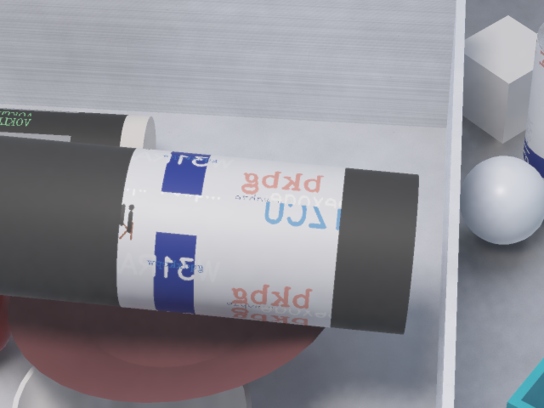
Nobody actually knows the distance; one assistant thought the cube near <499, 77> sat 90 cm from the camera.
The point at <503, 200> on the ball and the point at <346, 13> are 17 cm apart.
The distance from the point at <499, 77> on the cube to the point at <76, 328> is 35 cm.
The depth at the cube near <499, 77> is 113 cm.
